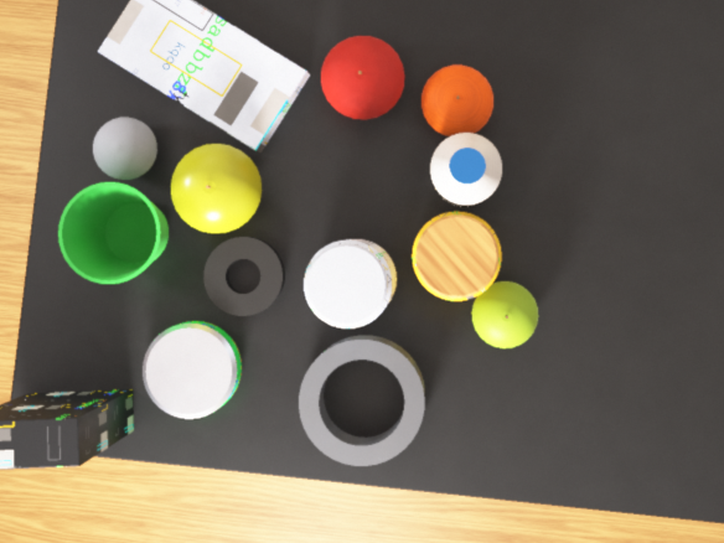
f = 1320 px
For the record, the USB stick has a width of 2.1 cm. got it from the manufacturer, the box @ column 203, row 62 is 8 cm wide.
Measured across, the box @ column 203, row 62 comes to 8 cm.
